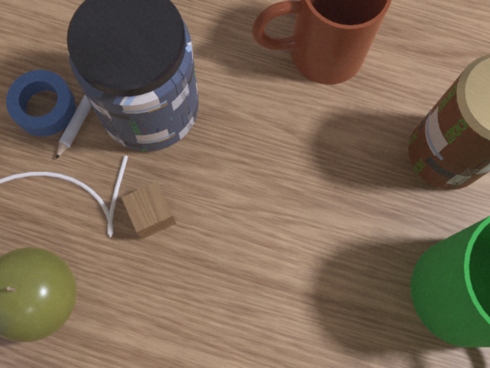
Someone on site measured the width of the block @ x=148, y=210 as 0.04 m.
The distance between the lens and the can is 0.534 m.
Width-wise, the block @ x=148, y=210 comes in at 0.04 m.
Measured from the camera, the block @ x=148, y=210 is 0.636 m away.
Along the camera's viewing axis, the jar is 0.539 m out.
